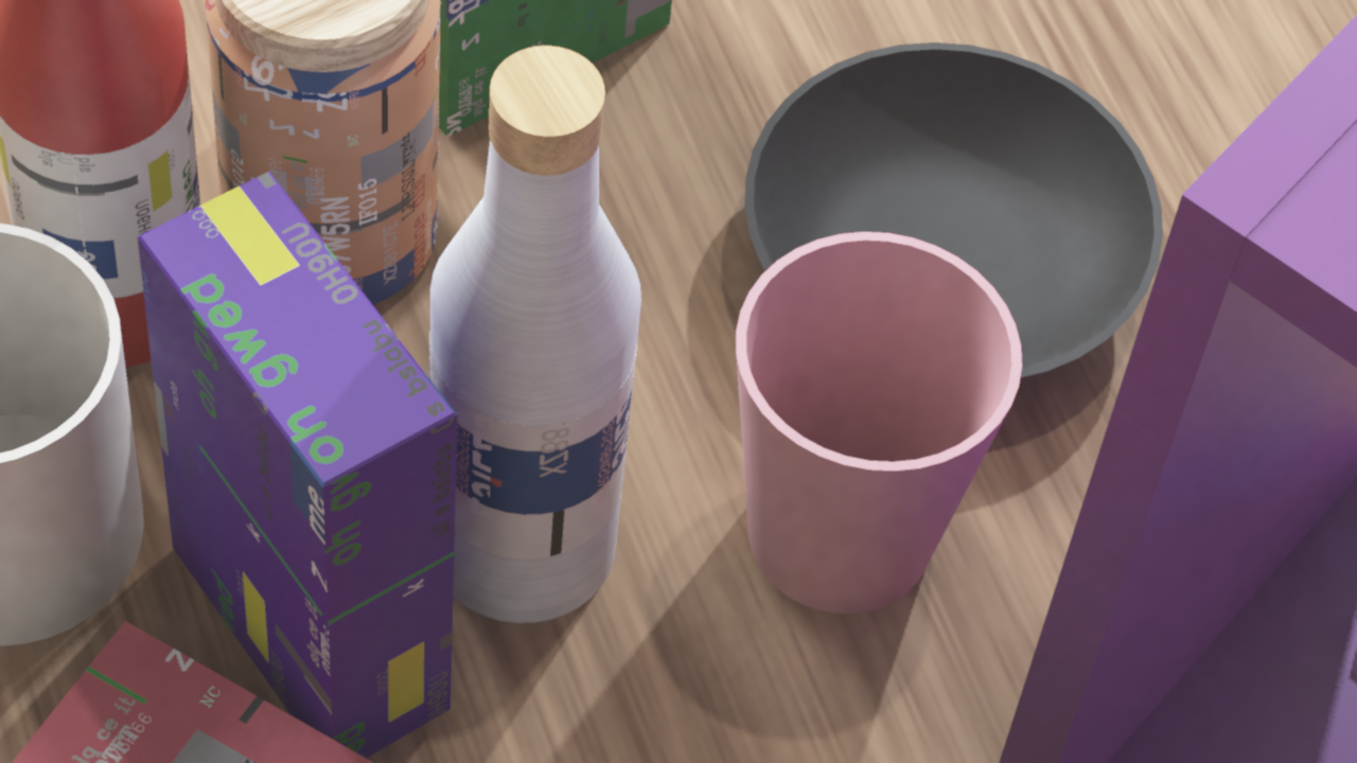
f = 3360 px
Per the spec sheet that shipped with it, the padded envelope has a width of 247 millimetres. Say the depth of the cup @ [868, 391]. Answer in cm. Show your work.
Actual size ≈ 7.9 cm
Edges: (741, 430), (1006, 412)
Size in pixels = √((1006 - 741)² + (430 - 412)²) = 266 px
Distance from the camera = focal length × actual size / size in pixels = 3360 × 7.9 / 266 = 99.8 cm
